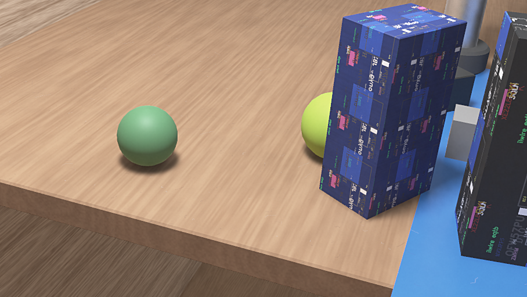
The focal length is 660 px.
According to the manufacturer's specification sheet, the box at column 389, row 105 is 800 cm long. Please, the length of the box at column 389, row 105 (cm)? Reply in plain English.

That 800 cm doesn't fit this picture. I'd estimate 19.1 cm.

